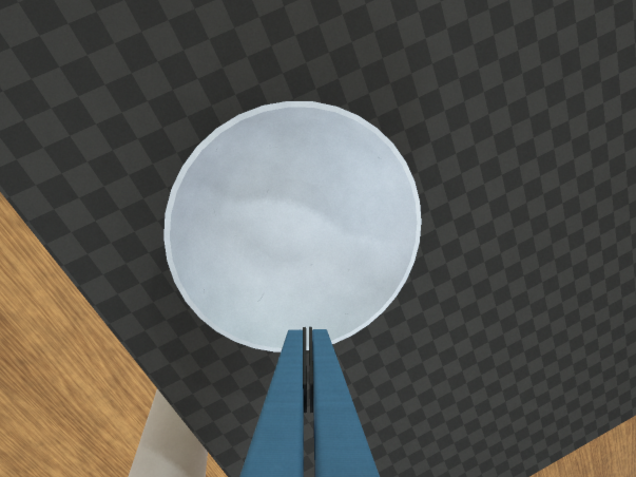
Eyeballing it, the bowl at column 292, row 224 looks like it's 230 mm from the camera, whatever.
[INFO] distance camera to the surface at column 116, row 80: 197 mm
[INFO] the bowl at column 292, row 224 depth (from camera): 243 mm
